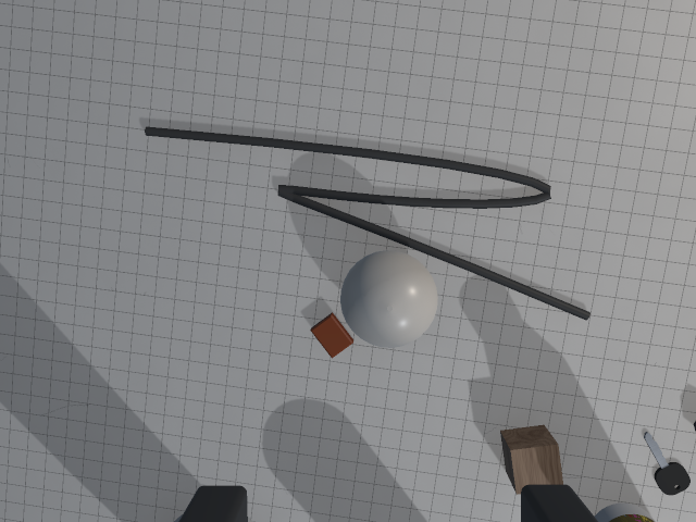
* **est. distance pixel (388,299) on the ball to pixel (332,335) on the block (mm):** 79
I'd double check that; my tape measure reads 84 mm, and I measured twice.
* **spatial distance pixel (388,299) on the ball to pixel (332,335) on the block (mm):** 84
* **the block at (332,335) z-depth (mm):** 434
